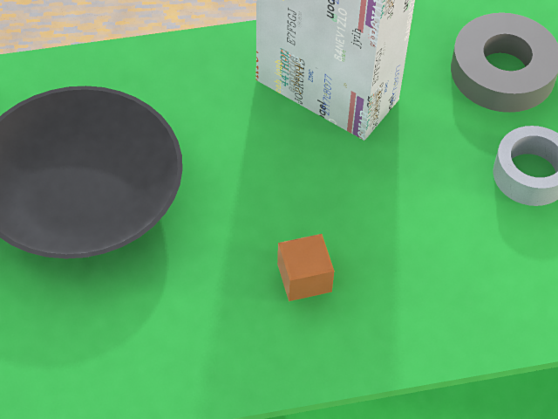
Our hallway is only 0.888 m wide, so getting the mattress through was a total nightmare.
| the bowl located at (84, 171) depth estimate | 0.753 m |
